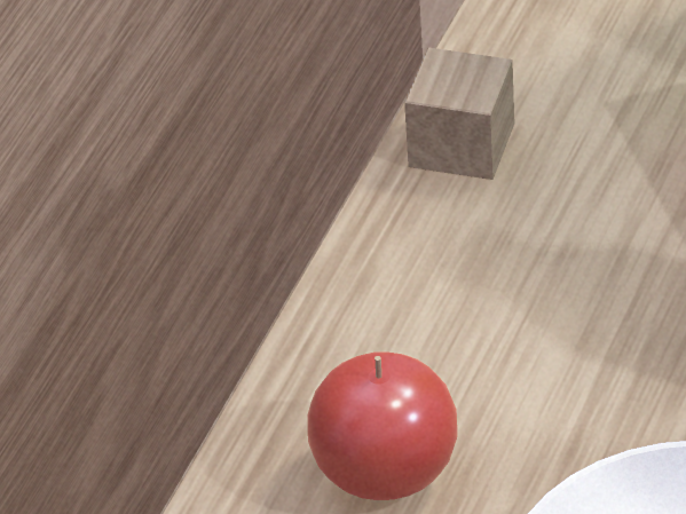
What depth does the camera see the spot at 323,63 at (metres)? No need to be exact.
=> 2.2 m.
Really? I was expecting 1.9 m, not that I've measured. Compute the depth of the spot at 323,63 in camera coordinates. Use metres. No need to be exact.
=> 2.2 m.
